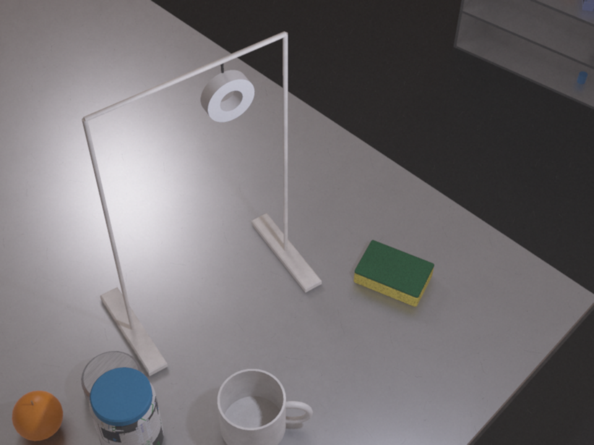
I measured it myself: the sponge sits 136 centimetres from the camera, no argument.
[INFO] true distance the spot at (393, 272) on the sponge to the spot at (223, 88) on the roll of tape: 42 centimetres
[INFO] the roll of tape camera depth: 107 centimetres
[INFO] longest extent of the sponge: 10 centimetres
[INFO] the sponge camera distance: 136 centimetres
